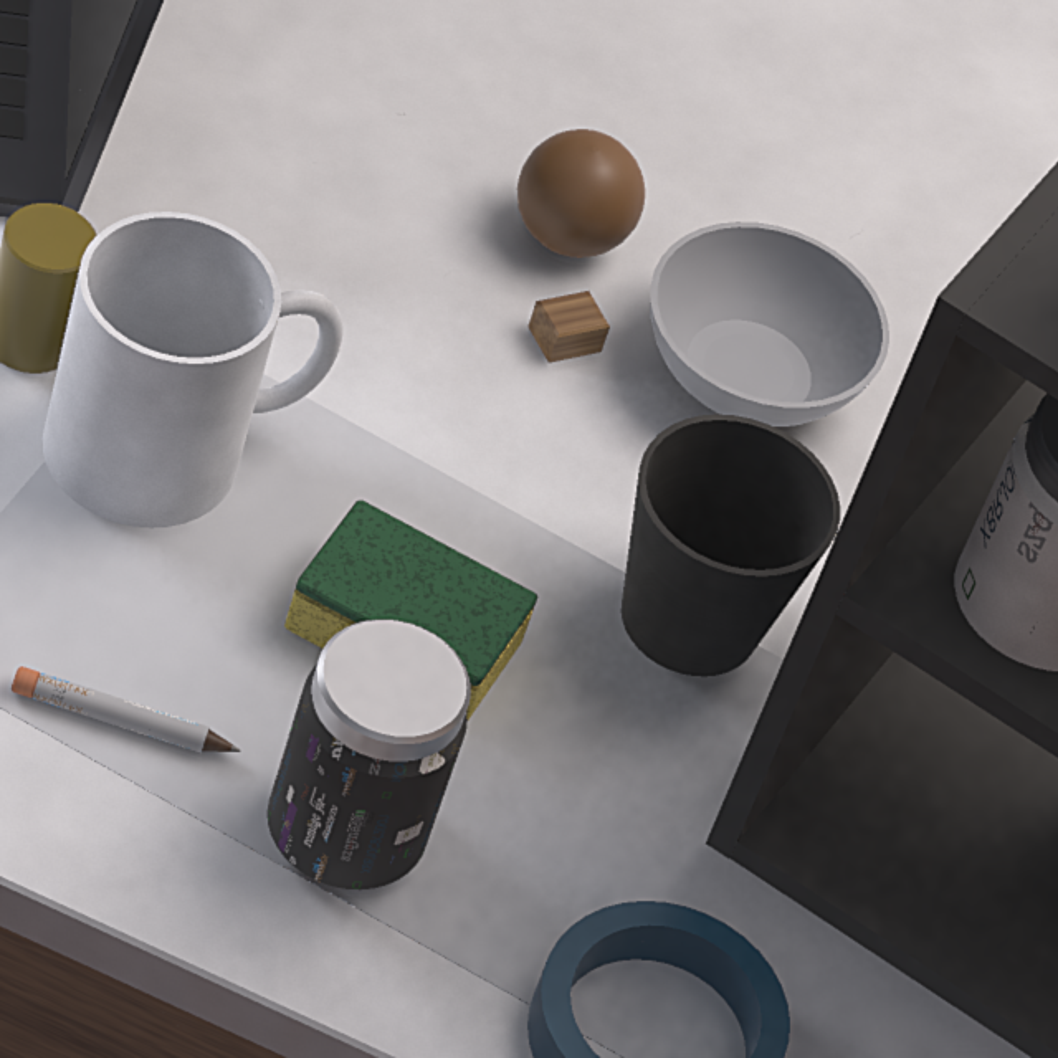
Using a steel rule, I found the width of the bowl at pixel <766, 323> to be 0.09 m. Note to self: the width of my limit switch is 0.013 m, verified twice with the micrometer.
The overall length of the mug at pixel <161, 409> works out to 0.11 m.
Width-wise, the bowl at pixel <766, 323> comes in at 0.09 m.
